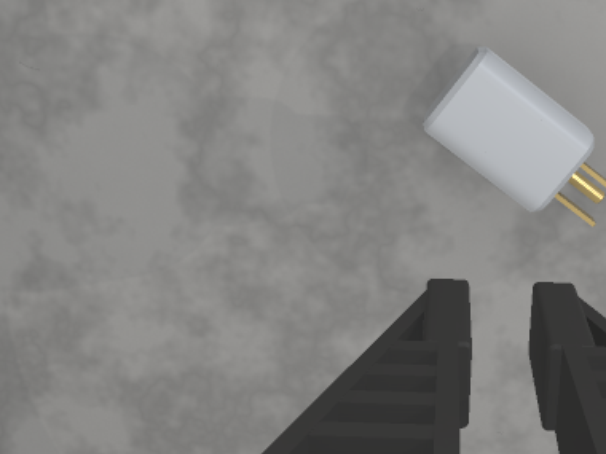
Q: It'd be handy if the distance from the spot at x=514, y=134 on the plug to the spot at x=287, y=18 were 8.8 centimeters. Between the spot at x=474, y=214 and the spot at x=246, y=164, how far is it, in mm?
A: 81 mm
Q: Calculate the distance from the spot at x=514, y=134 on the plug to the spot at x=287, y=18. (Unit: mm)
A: 86 mm
